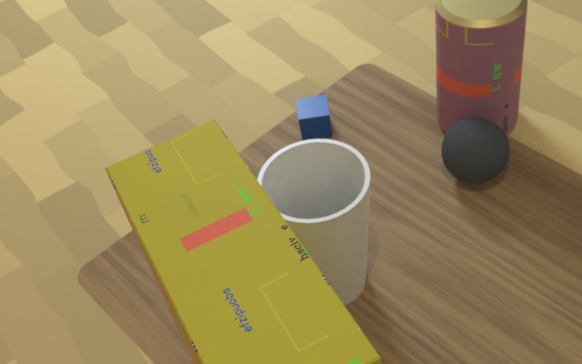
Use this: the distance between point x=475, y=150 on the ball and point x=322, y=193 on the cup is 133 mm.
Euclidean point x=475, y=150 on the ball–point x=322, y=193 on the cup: 133 mm
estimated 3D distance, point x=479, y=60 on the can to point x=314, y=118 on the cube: 160 mm
